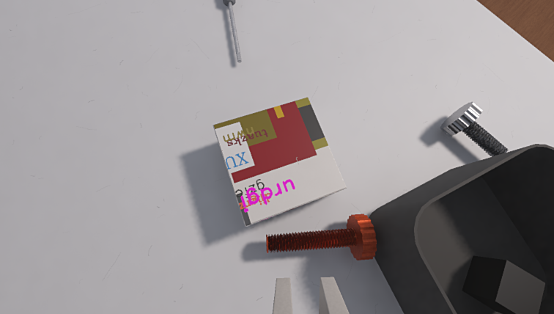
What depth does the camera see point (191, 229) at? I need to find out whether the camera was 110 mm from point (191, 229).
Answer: approximately 236 mm
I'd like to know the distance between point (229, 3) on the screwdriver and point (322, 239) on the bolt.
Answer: approximately 272 mm
